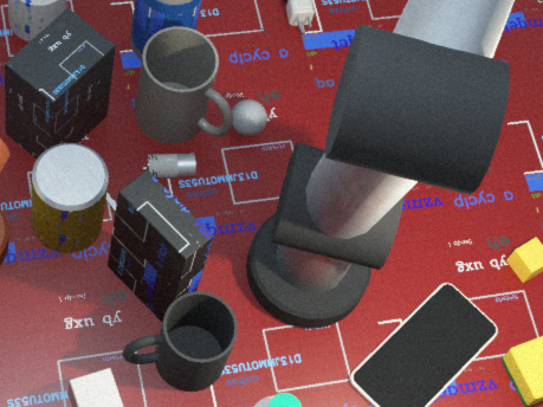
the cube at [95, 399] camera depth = 1.29 m
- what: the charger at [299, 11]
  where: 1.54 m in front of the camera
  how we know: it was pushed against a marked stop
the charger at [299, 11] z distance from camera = 1.54 m
